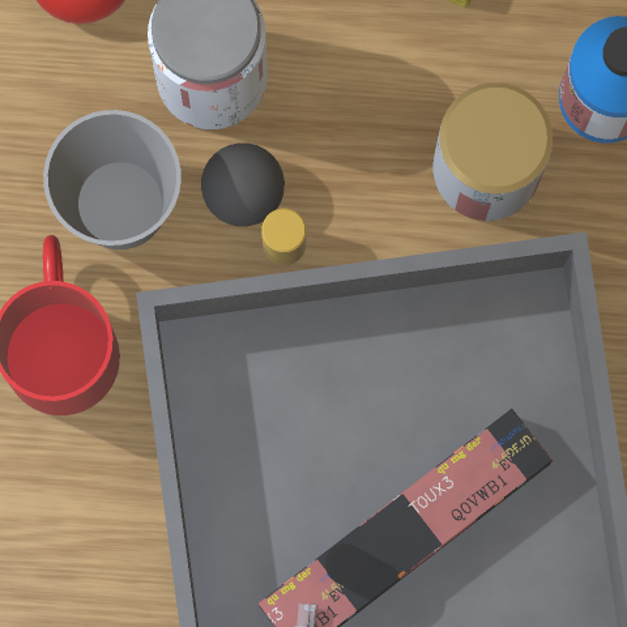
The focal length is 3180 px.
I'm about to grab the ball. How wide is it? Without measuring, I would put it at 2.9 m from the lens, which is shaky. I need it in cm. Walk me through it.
Distance from the camera ≈ 213.7 cm
Opposite edges: (201, 184), (284, 184)
Size in the image = 284 − 201 = 83 px
True size = distance from the camera × size in the image ÷ focal length = 213.7 × 83 ÷ 3180 = 5.6 cm
